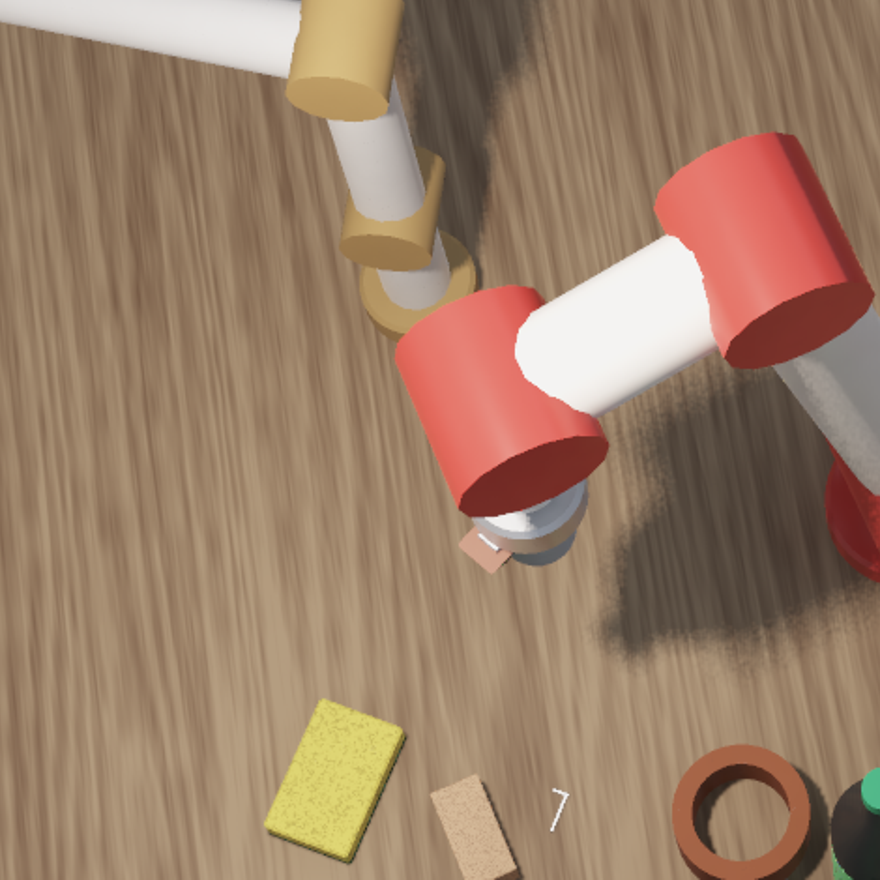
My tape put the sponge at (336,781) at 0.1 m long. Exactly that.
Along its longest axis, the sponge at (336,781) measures 0.1 m.
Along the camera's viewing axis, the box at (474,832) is 2.3 m out.
